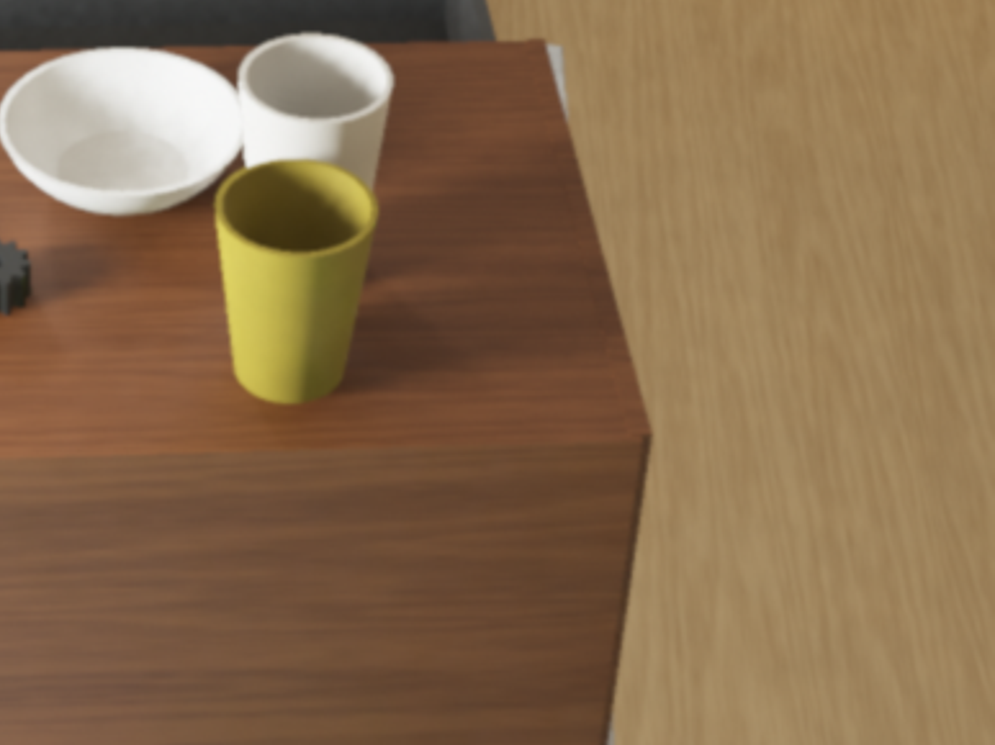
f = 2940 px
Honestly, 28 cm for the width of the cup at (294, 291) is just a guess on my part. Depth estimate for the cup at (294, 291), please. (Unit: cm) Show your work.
Real size ≈ 6.0 cm
Endpoints: (224, 280), (361, 280)
Apparent size = 361 - 224 = 137 px
Distance from the camera = focal length · real size / apparent size = 2940 · 6.0 / 137 = 128.8 cm
